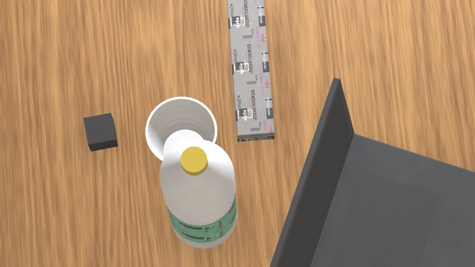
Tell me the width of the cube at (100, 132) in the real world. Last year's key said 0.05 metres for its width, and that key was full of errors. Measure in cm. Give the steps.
Depth ≈ 196.2 cm
Edge pixels: (86, 134), (115, 129)
Size in the image = sqrt((115 - 86)^2 + (134 - 129)^2) = 29 px
Focal length ≈ 1490 px
Real size = depth * size in the image / focal length = 196.2 * 29 / 1490 = 3.8 cm
